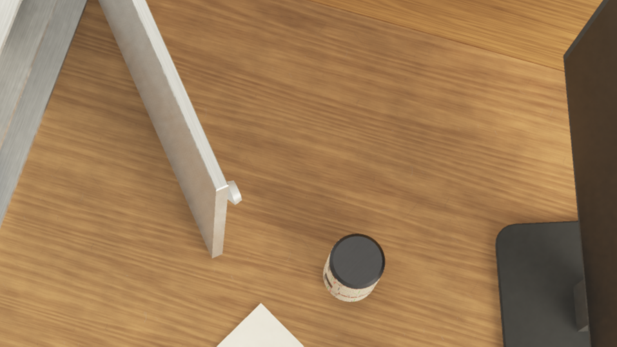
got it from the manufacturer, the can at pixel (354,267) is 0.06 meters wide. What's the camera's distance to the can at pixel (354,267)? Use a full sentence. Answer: The distance from the camera to the can at pixel (354,267) is 2.23 meters.
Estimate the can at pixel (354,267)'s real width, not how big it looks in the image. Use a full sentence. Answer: The span of the can at pixel (354,267) from edge to edge is 0.06 meters.
